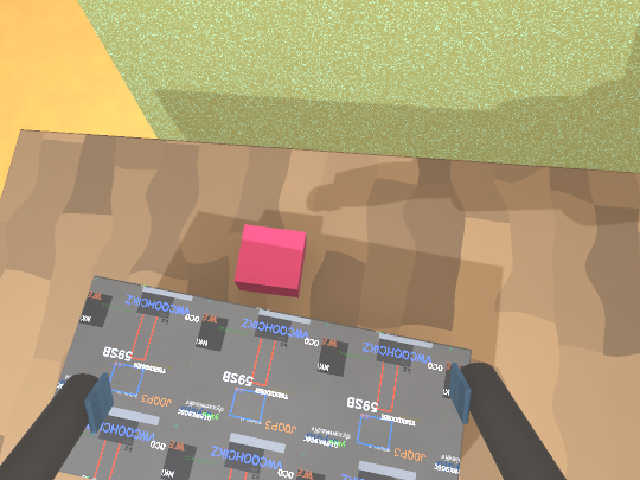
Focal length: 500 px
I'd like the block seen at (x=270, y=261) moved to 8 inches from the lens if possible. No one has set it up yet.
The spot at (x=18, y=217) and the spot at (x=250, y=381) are 9 inches apart.
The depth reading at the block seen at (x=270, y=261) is 12 inches.
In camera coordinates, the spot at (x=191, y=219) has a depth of 13 inches.
